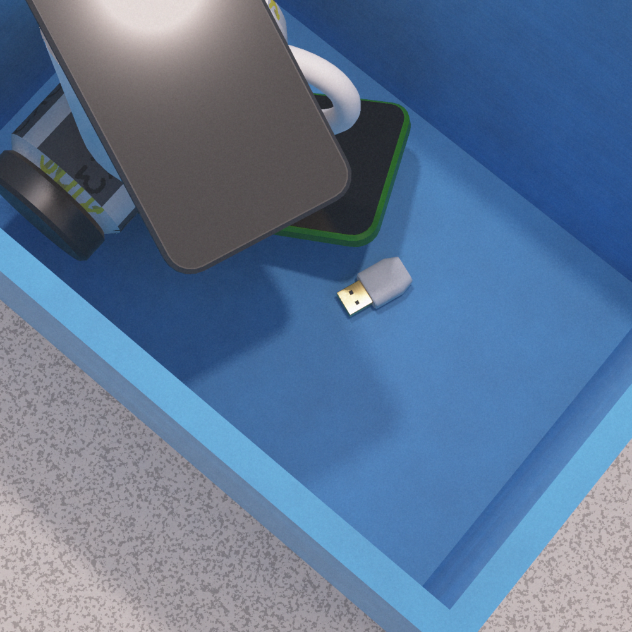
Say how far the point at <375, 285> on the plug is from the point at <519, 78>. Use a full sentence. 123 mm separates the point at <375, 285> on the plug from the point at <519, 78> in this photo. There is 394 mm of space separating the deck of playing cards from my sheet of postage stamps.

From the point at <375, 285> on the plug to the point at <519, 78> it is 123 mm.

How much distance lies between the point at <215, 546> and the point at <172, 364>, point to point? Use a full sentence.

The direct distance between the point at <215, 546> and the point at <172, 364> works out to 83 mm.

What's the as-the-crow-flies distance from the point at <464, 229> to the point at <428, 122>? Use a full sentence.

Going straight from the point at <464, 229> to the point at <428, 122> covers 54 mm.

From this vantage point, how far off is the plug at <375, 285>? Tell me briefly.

The plug at <375, 285> is at a depth of 594 mm.

